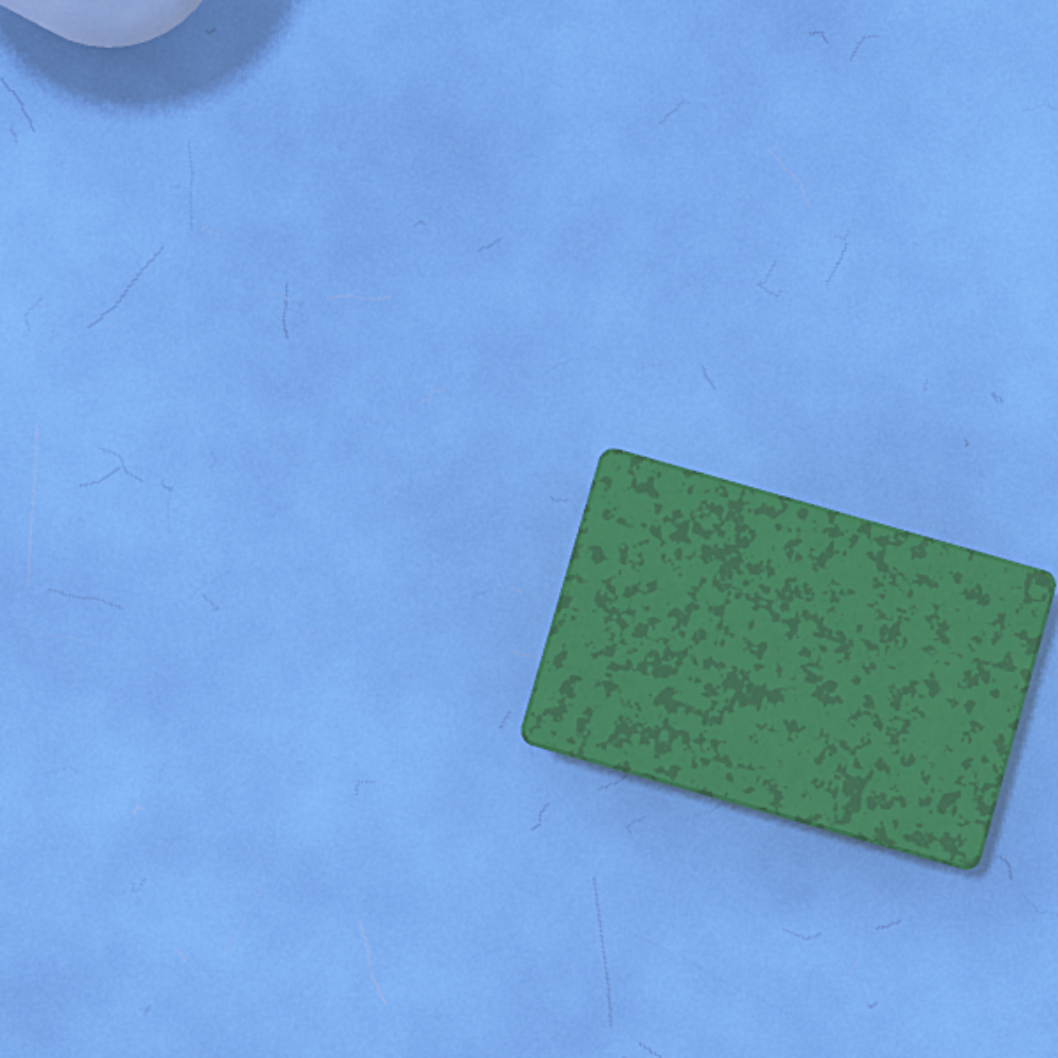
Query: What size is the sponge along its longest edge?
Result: About 103 mm
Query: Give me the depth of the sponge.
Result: About 510 mm
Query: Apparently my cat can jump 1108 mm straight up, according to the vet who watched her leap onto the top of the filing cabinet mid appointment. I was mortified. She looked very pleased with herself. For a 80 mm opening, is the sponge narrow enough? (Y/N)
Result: Y
